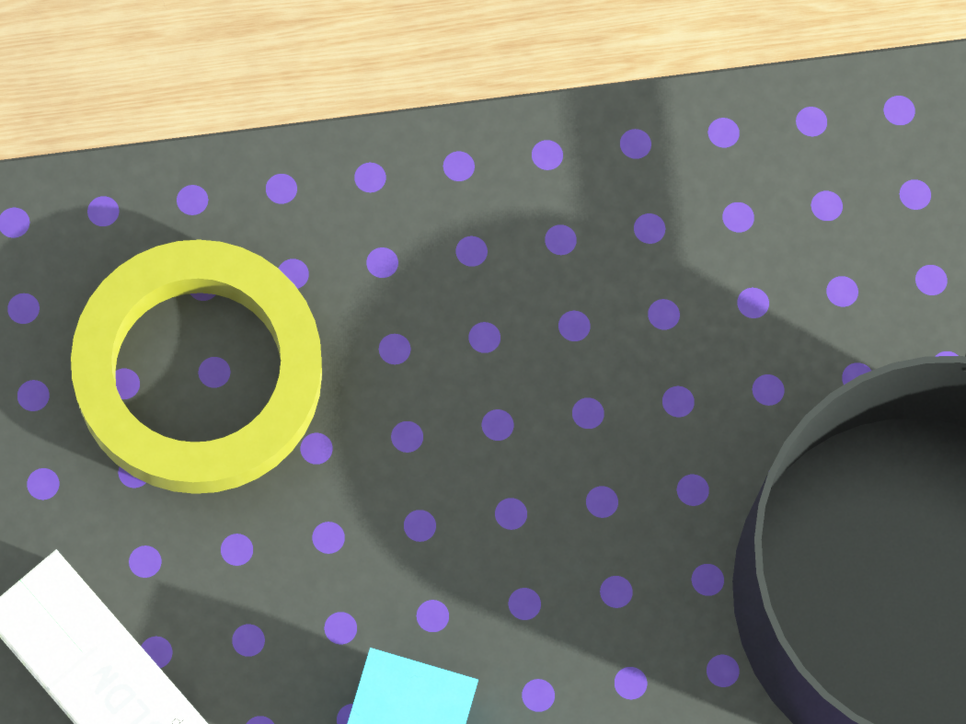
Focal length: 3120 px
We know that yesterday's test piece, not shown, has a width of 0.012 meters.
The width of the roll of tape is 0.11 meters.
